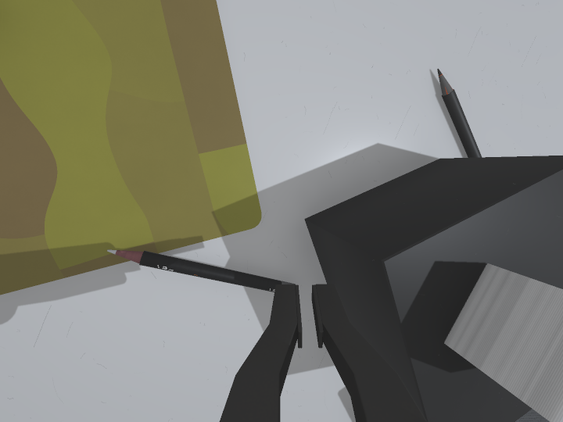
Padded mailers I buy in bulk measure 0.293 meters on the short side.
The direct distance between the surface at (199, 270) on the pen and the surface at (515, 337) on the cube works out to 0.177 meters.
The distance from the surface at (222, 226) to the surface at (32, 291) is 0.126 meters.
